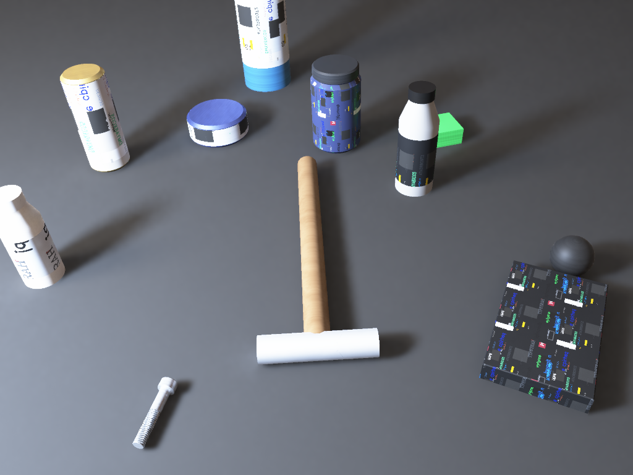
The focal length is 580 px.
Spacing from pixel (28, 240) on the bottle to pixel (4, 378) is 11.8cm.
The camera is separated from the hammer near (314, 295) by 49.2cm.
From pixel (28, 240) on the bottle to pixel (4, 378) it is 11.8cm.
